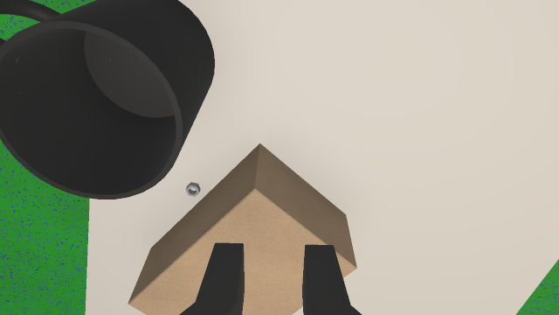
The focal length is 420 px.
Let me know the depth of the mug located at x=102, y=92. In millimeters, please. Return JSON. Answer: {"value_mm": 289}
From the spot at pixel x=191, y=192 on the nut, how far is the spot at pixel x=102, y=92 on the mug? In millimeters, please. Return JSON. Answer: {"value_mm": 99}
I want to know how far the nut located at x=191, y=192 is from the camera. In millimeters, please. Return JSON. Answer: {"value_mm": 331}
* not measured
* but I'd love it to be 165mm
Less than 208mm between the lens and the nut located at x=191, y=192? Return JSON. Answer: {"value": false}
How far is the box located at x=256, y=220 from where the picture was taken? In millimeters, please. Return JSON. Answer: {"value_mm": 268}
